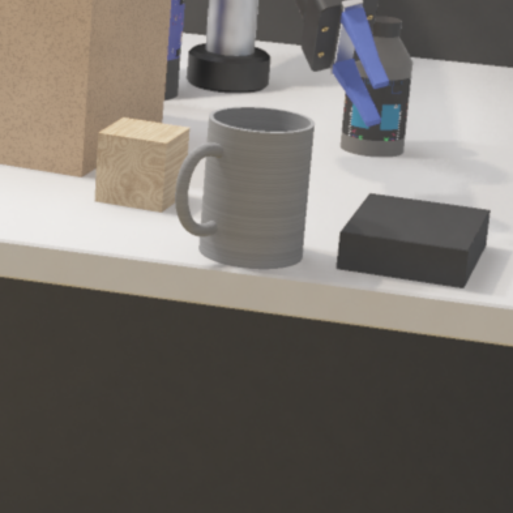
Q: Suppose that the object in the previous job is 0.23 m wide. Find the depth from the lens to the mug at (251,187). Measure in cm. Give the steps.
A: Physical span ≈ 10.1 cm
Opposite edges: (176, 180), (307, 192)
Apparent span = √((307 − 176)² + (192 − 180)²) = 132 px
Focal length ≈ 2140 px
Depth = focal length × physical span / apparent span = 2140 × 10.1 / 132 = 163.7 cm
